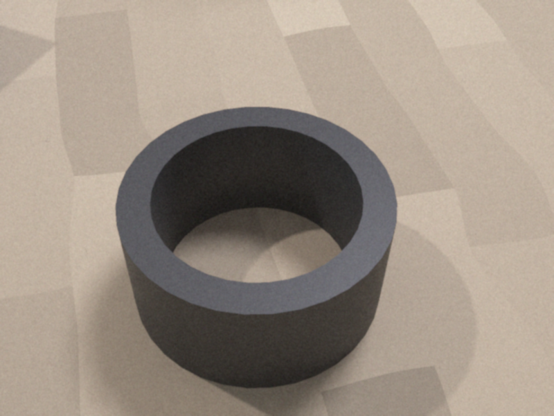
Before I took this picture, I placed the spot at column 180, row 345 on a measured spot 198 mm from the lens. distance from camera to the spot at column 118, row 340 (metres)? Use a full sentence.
Relative to the camera, the spot at column 118, row 340 sits at a depth of 0.215 metres.

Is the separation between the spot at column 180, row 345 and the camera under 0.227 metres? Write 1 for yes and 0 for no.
1

